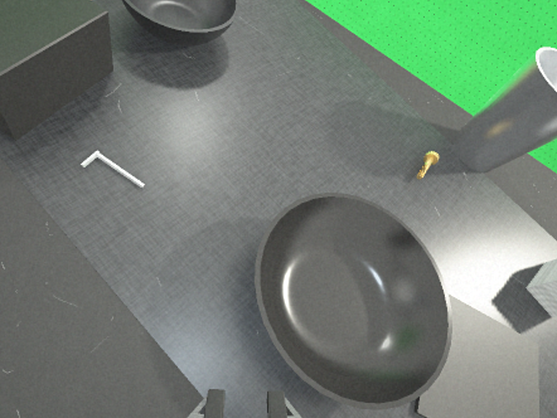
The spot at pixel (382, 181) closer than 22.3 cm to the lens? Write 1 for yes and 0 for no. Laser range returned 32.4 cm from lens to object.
0
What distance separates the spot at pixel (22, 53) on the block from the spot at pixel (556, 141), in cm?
about 78.6 cm
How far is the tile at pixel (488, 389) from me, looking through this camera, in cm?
about 25.2 cm
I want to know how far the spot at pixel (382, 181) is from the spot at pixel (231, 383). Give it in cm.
about 22.3 cm
